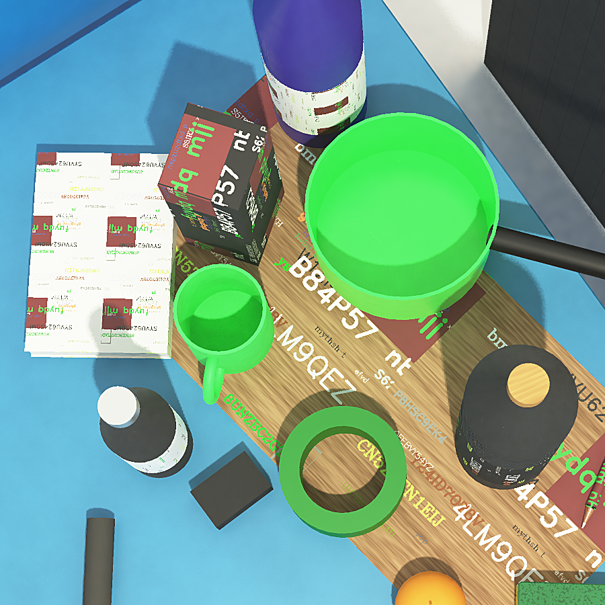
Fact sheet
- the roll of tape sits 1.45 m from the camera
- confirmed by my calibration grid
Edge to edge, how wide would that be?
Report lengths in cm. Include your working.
Distance = 145.0 cm (given)
Opposite edges: (279, 471), (406, 471)
Size in pixels = 406 − 279 = 127 px
Focal length ≈ 1660 px
Real size = distance × size in pixels / focal length = 145.0 × 127 / 1660 = 11.1 cm
